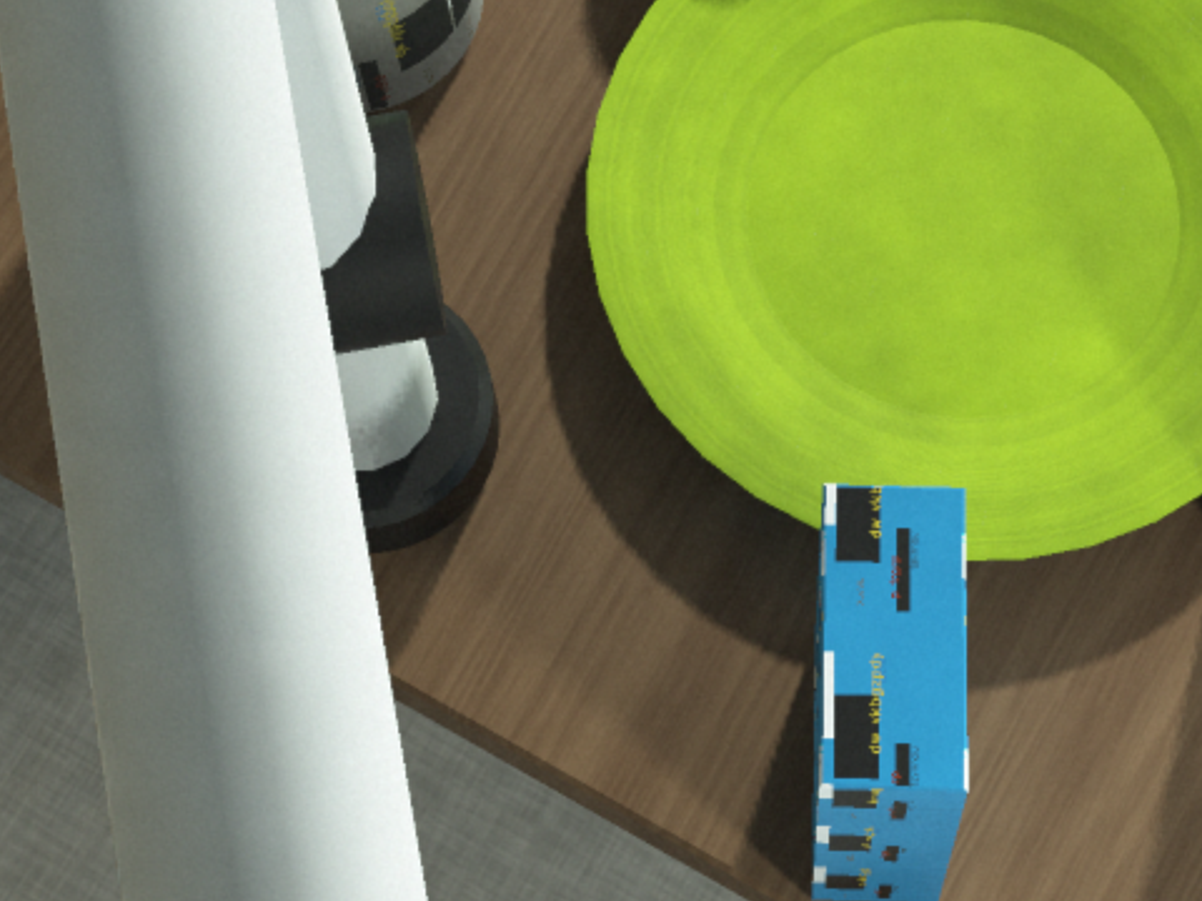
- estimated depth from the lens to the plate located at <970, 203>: 102 centimetres
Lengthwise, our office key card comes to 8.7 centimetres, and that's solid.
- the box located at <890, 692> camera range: 80 centimetres
